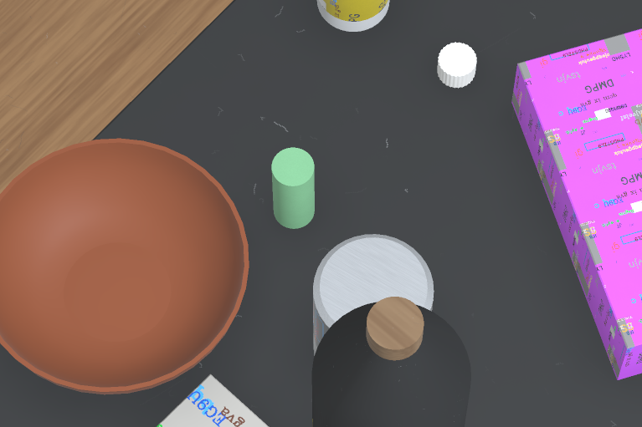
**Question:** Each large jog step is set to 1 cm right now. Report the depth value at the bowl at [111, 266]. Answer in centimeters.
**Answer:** 169 cm

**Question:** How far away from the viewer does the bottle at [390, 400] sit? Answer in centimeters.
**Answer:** 137 cm

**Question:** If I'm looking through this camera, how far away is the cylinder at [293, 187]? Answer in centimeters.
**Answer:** 164 cm

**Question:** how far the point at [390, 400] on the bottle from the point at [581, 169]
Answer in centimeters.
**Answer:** 34 cm

